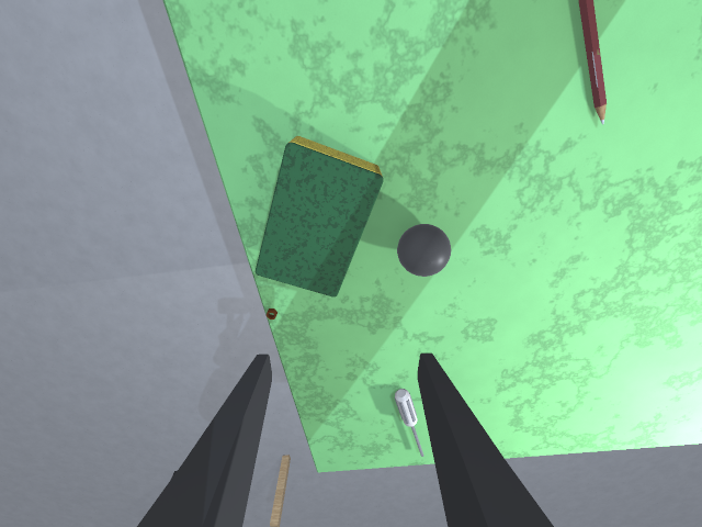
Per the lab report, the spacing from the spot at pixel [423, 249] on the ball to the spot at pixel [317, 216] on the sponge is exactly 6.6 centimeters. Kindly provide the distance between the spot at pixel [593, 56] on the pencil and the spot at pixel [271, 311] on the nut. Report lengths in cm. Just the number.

25.1

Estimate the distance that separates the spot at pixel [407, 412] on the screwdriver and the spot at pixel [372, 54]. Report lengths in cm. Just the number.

27.8

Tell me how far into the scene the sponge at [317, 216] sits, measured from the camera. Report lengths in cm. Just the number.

18

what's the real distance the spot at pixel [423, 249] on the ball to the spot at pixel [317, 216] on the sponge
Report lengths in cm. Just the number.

6.6

